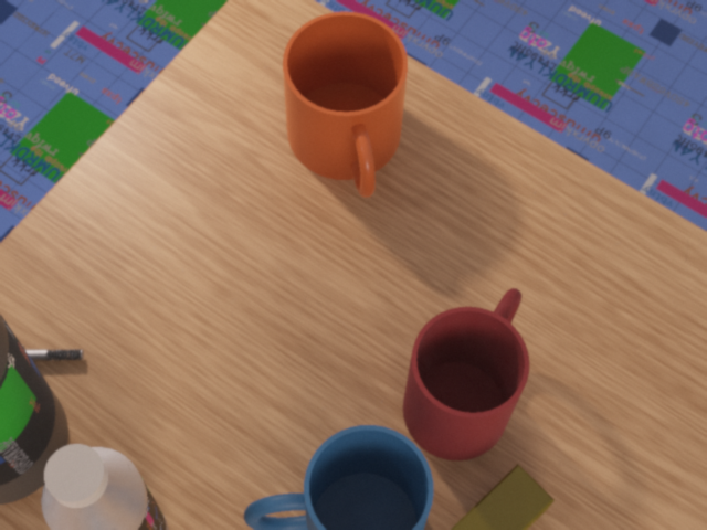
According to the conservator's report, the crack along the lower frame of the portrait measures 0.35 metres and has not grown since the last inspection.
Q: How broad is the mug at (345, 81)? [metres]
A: 0.081 metres.
